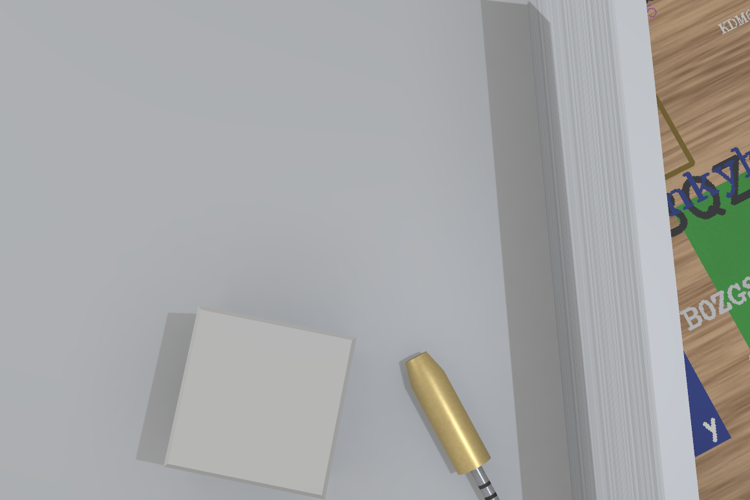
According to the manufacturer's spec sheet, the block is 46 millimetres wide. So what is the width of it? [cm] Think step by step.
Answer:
Physical size ≈ 4.6 cm (as stated)
Answer: 4.6 cm
